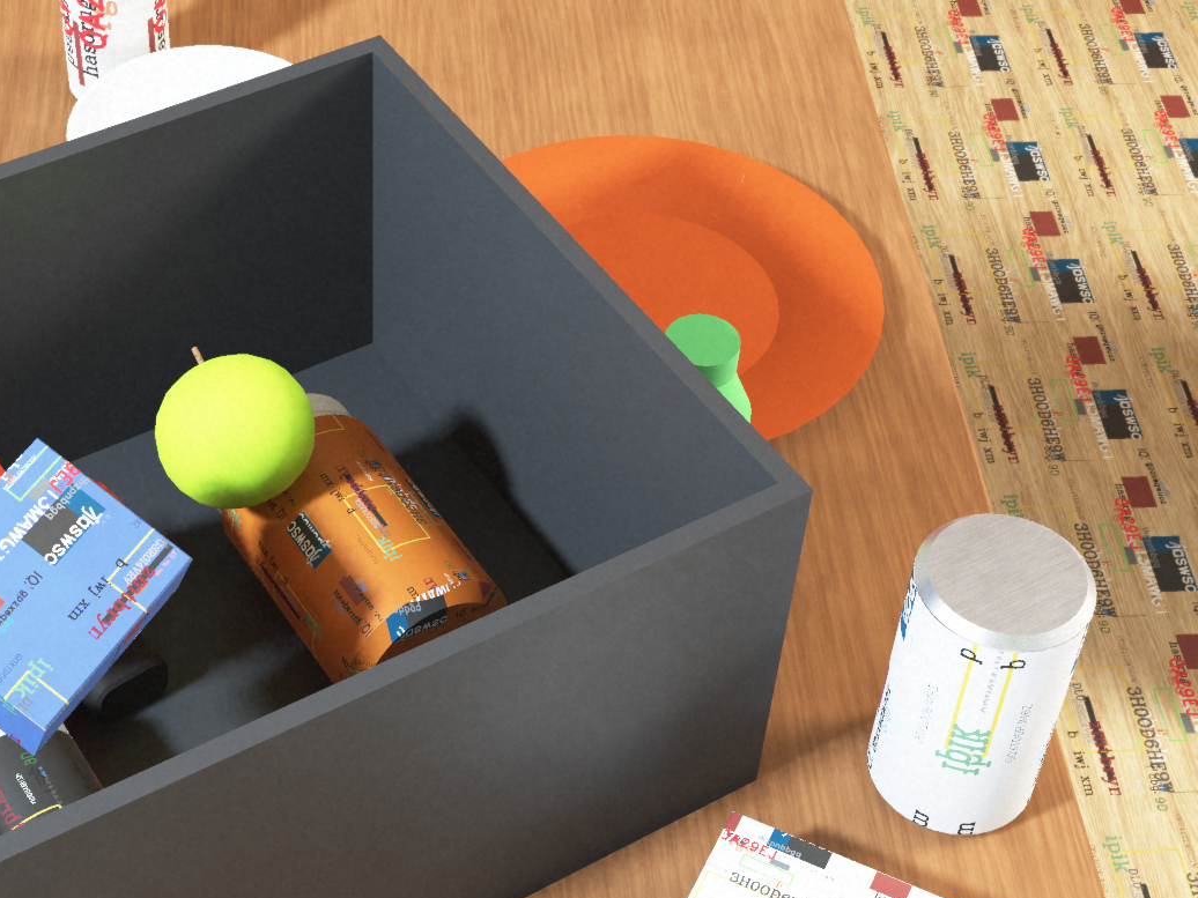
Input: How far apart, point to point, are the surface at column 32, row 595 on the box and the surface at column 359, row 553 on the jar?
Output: 15.9 cm.
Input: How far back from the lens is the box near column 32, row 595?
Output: 80.9 cm.
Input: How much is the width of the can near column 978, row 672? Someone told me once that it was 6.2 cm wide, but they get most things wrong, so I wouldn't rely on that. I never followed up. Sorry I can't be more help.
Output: 6.4 cm.
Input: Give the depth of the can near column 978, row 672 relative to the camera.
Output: 85.8 cm.
